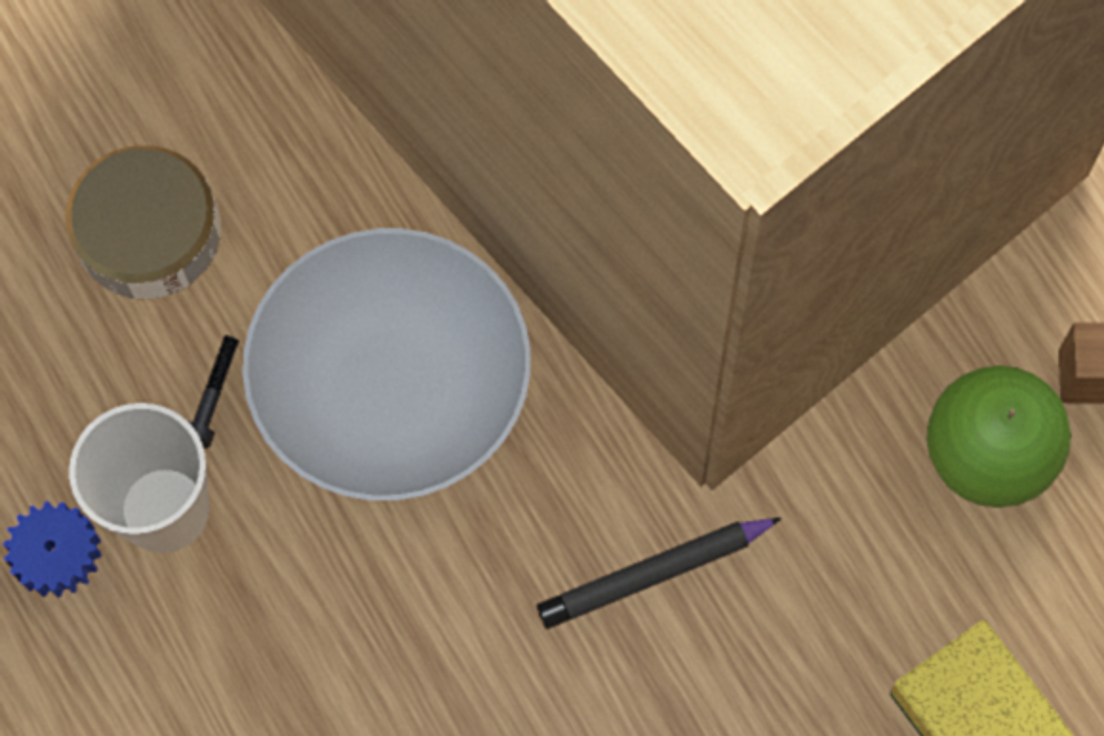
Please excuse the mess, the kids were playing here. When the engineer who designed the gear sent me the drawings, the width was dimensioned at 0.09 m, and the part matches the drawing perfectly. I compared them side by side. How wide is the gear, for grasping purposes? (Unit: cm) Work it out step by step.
Real size = 9.0 cm, as given
Answer: 9.0 cm
